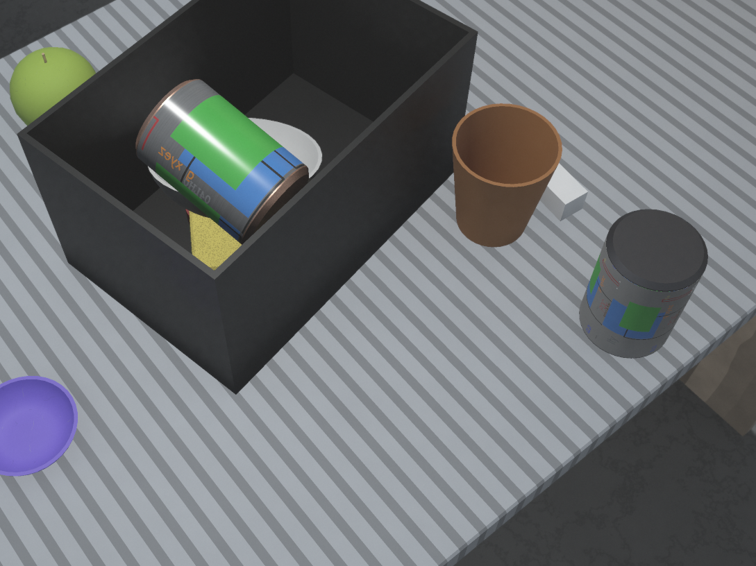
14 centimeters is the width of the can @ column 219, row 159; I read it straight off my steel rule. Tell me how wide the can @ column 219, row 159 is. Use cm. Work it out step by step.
Physical size = 14.0 cm (your figure)
No estimate is needed, so the answer is 14.0 cm.
